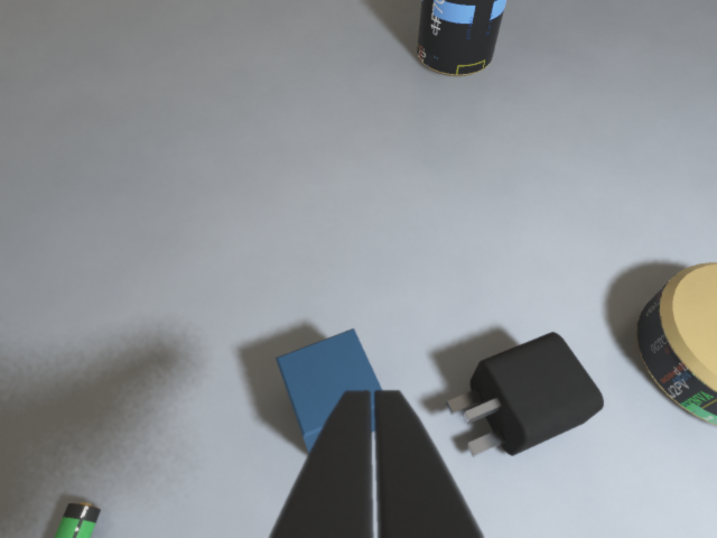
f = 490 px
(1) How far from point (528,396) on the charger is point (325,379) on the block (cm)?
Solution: around 9.2 cm
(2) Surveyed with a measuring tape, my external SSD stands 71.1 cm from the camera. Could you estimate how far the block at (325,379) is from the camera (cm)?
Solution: around 22.4 cm
